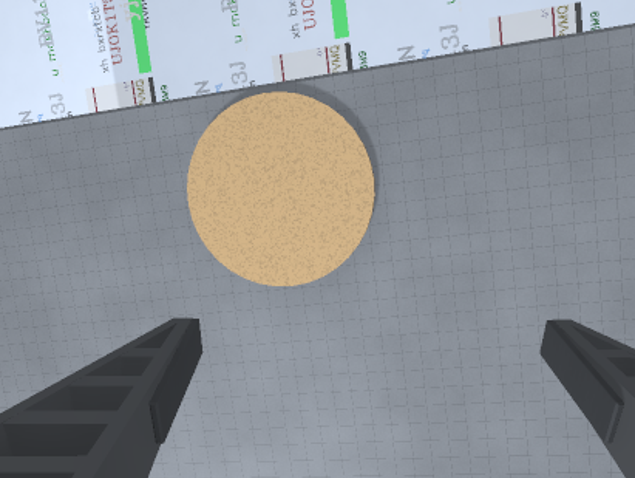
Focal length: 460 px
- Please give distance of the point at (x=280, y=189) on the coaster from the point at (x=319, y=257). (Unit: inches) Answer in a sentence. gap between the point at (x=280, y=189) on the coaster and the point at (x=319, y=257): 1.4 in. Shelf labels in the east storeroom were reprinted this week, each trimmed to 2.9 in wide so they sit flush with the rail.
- The stated value is 1.4 in.
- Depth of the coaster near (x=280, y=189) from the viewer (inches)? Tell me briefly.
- 8.2 in.
